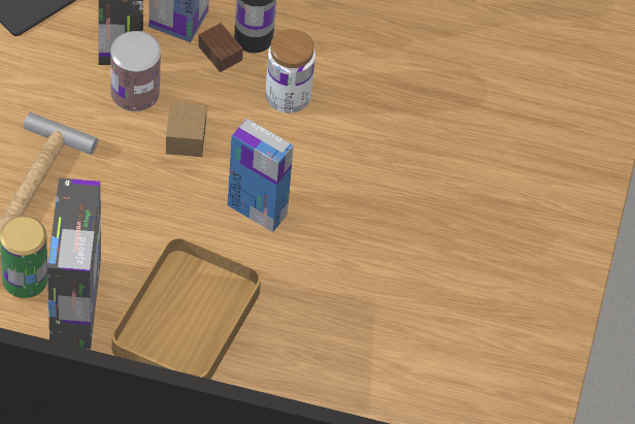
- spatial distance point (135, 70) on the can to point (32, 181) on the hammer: 0.22 m
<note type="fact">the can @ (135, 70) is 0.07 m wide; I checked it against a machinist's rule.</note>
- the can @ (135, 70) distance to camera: 4.36 m
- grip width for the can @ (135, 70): 0.07 m
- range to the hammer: 4.35 m
